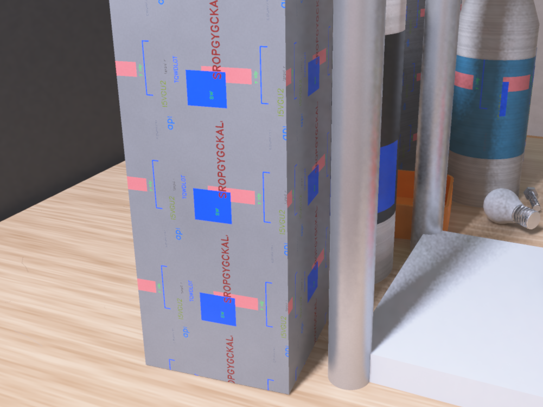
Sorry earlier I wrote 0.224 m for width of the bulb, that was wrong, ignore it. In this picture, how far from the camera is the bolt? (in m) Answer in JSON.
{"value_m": 0.515}
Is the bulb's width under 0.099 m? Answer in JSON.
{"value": true}
